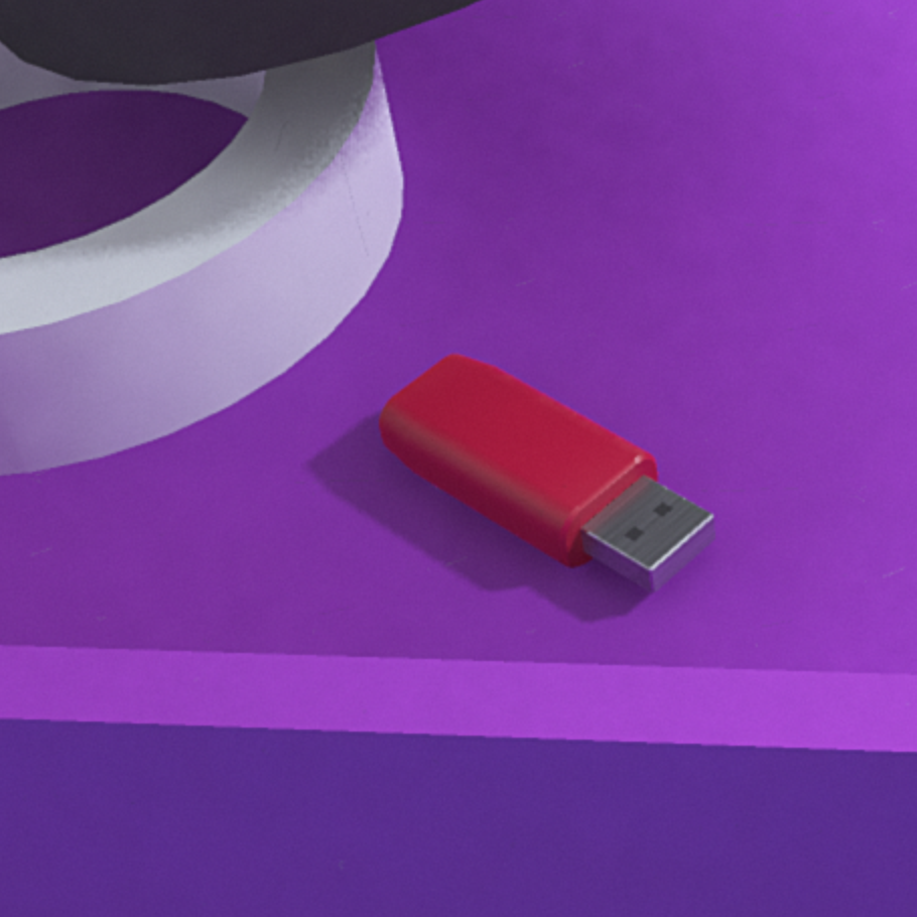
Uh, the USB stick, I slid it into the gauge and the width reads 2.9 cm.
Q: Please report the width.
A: 2.9 cm
